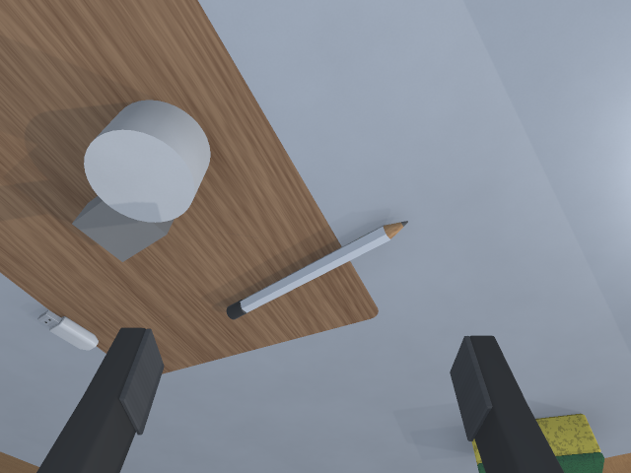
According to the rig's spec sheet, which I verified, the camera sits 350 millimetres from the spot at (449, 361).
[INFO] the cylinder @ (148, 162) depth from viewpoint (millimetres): 202
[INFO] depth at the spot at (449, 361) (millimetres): 350
